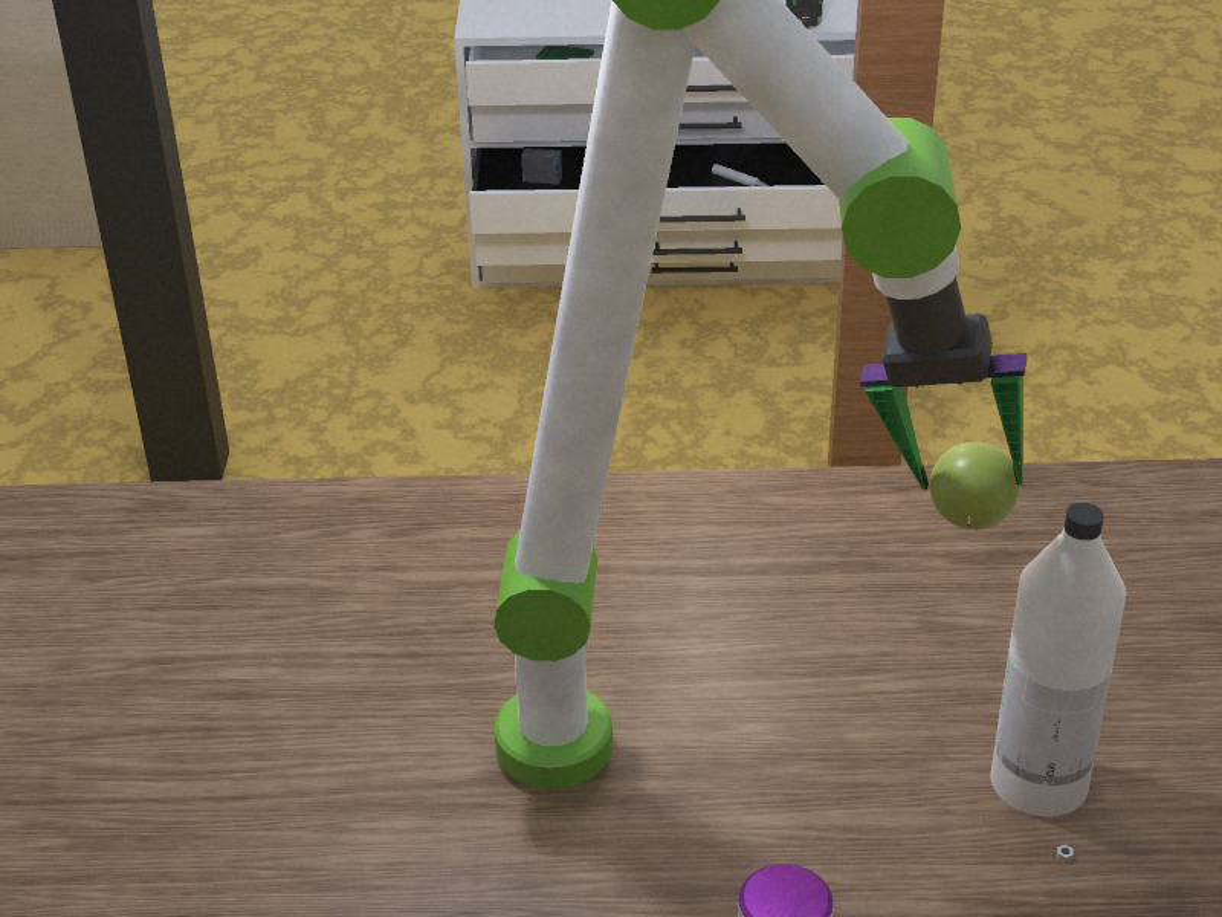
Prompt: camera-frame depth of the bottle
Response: 1.57m

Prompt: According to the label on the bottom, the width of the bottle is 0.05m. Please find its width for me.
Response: 0.05m

